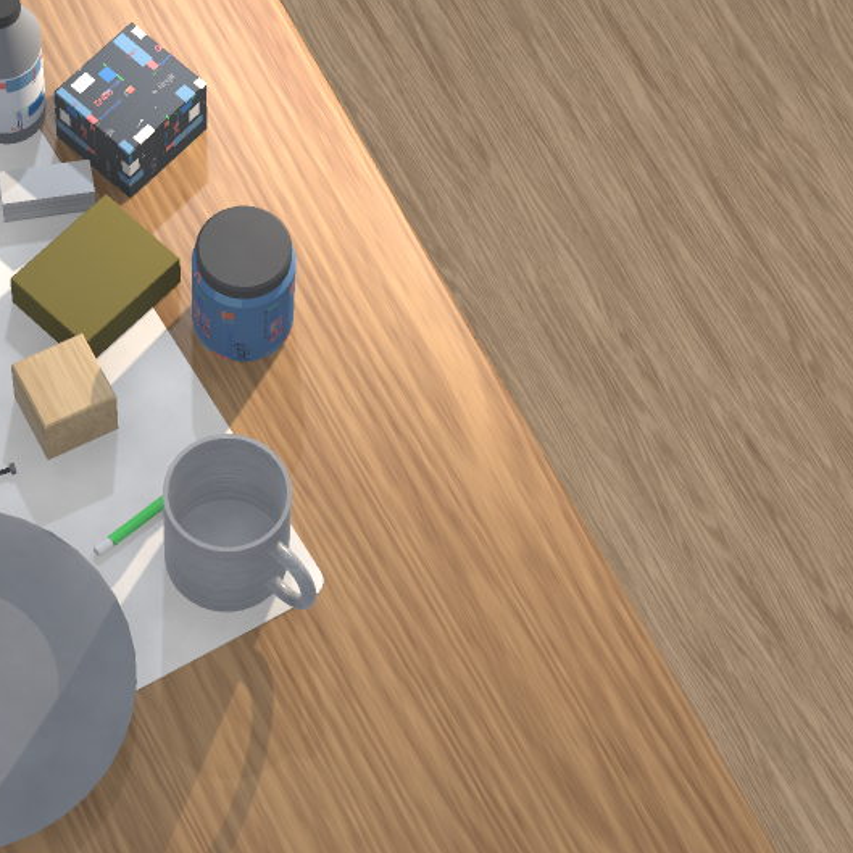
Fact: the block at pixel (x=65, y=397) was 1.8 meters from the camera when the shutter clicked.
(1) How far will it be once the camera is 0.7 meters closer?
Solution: 1.1 meters.
